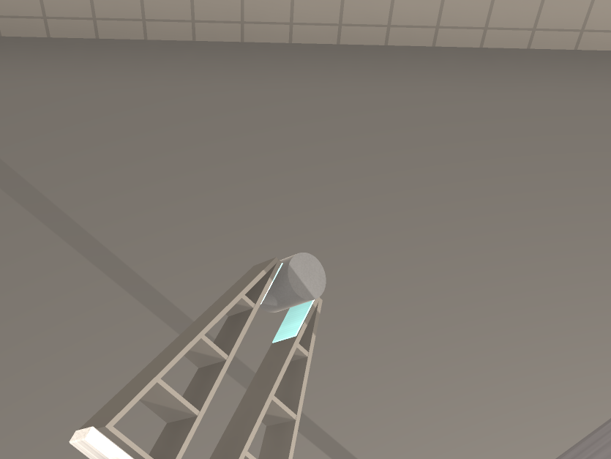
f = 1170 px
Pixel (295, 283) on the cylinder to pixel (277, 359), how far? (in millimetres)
33
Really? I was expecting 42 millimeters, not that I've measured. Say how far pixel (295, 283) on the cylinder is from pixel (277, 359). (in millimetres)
33
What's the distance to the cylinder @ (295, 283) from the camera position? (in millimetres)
496
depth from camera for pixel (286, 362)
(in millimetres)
487
